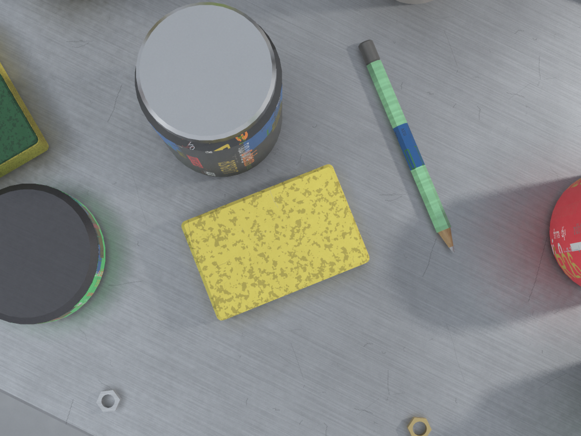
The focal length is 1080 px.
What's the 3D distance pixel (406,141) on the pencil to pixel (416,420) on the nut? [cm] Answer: About 17.3 centimetres
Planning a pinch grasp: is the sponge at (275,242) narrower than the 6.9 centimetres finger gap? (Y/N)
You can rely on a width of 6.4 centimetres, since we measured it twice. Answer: Y
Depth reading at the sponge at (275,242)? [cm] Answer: About 65.6 centimetres
